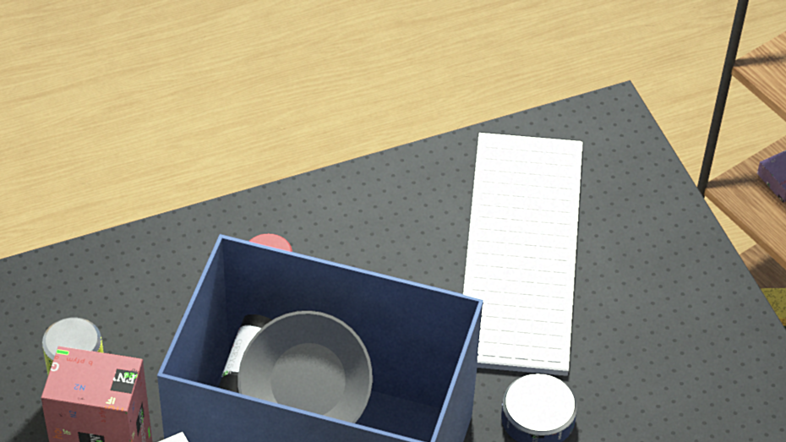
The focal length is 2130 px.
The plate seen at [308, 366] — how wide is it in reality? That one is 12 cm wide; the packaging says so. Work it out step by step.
Actual size ≈ 12.0 cm (your figure)
There's nothing to calculate: the width is 12.0 cm.
